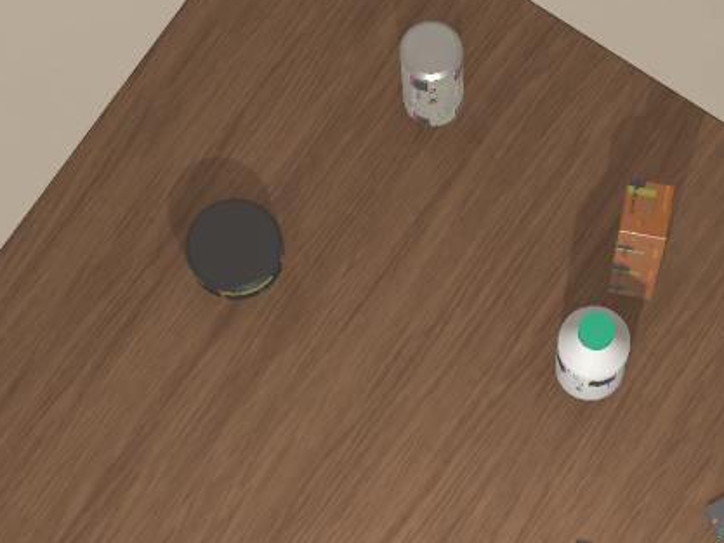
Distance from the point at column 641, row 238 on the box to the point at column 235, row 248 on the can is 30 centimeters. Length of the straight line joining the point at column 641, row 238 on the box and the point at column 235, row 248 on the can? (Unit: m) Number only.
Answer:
0.3
